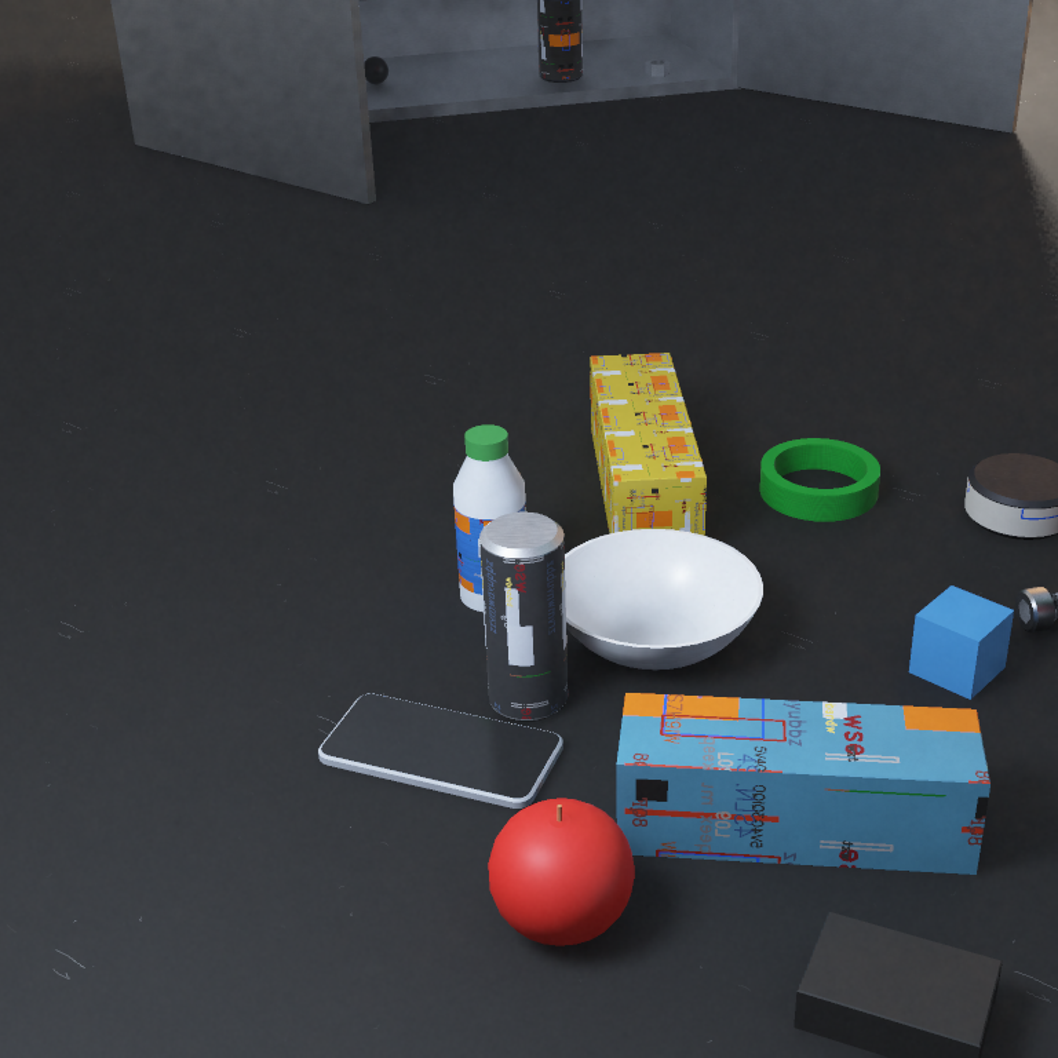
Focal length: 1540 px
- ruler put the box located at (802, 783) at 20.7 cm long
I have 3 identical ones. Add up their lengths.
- Going by the figure you gave, it's 62.1 cm.
